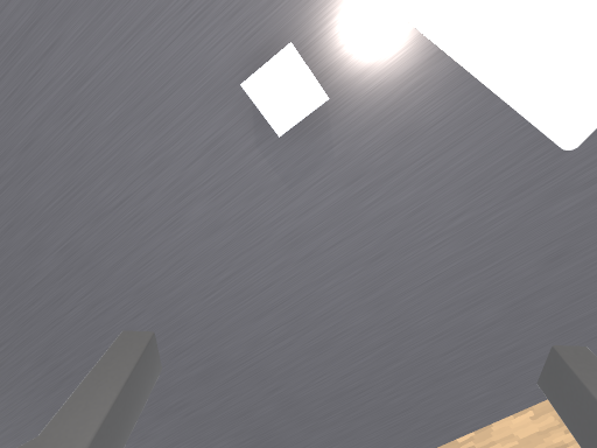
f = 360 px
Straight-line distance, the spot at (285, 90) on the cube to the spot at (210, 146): 10.6 centimetres.
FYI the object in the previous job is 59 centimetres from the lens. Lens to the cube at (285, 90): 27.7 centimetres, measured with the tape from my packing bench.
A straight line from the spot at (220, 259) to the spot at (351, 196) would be 15.7 centimetres long.
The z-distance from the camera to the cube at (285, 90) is 27.7 centimetres.
